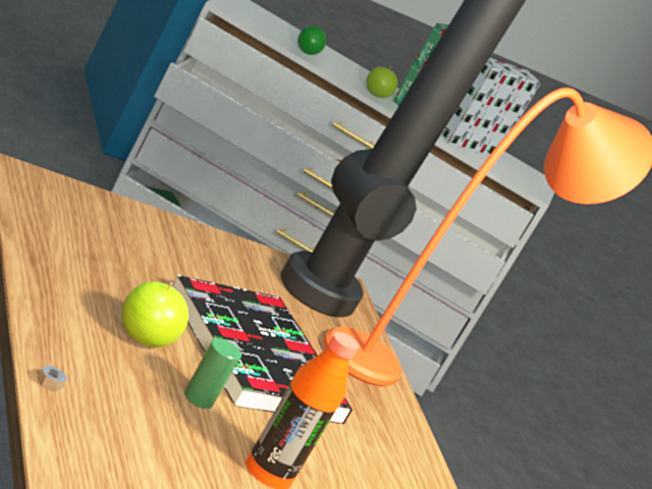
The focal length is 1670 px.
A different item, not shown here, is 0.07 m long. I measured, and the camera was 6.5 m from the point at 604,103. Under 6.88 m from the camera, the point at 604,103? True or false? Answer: true
